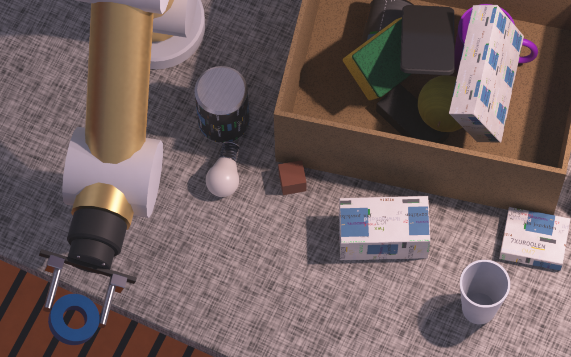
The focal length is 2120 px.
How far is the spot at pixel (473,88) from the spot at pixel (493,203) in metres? Approx. 0.21 metres.
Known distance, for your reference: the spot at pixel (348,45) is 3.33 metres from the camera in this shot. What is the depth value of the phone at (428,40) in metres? Approx. 3.14 metres.
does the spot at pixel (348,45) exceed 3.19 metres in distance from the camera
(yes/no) Yes.
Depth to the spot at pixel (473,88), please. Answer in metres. Approx. 3.07 metres.
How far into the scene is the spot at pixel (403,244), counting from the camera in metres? Approx. 3.14 metres.
